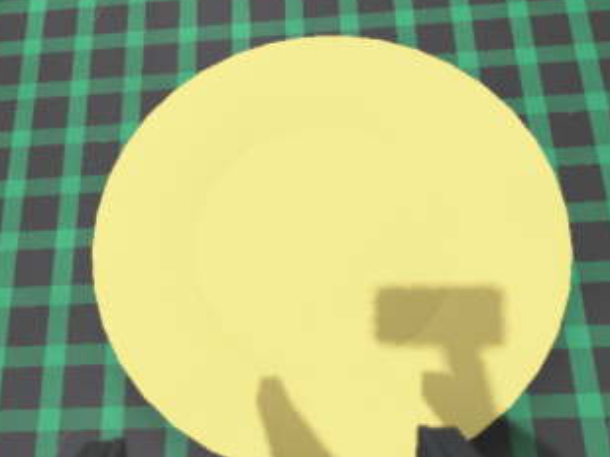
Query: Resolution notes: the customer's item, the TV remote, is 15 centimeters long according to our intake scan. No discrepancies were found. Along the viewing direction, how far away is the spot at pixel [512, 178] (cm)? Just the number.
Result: 27.4
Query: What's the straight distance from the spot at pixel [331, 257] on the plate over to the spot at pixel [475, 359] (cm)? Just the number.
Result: 8
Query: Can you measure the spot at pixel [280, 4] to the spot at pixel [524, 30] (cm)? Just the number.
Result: 13.5
